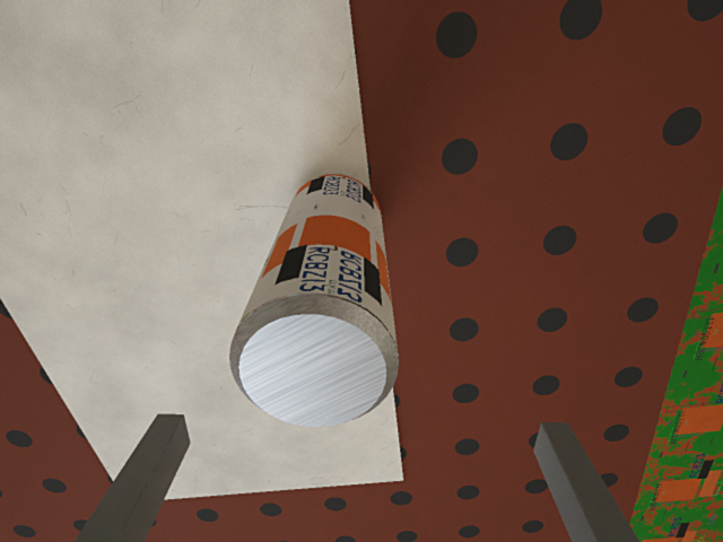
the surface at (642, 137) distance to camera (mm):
230
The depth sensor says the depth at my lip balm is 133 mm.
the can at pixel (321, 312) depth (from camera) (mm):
120
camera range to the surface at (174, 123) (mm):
223
